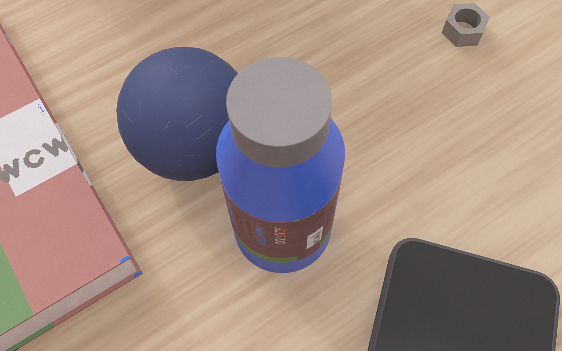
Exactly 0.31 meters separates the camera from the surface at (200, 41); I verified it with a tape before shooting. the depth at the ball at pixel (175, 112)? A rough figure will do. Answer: 0.23 meters
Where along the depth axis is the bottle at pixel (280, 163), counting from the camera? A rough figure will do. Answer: 0.17 meters
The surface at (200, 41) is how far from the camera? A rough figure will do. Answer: 0.31 meters
